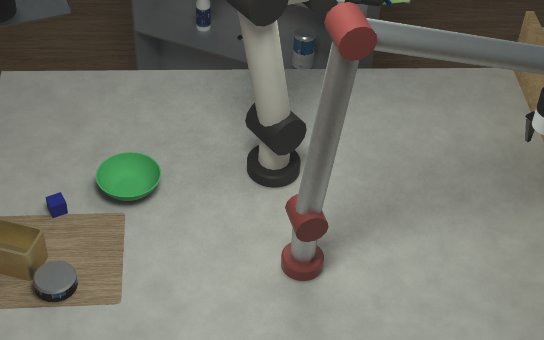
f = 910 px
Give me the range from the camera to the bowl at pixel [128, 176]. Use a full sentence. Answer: The bowl at pixel [128, 176] sits 6.7ft from the camera.
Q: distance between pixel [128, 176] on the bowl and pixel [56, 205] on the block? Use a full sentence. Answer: In the real scene, pixel [128, 176] on the bowl and pixel [56, 205] on the block are separated by 0.6ft, point to point.
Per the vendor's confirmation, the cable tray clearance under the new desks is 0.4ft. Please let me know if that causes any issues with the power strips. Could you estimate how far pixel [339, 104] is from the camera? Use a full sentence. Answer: The camera sees pixel [339, 104] at a depth of 5.1ft.
